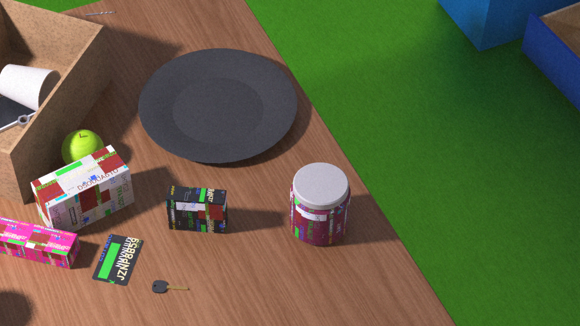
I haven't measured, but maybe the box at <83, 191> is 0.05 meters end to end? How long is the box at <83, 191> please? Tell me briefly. Around 0.15 meters long.
